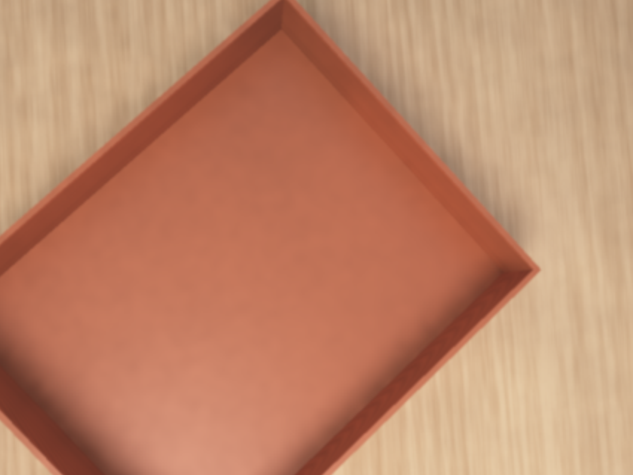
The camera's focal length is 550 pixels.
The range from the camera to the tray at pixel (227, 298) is 35 cm.
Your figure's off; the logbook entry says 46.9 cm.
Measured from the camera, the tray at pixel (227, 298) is 46.9 cm away.
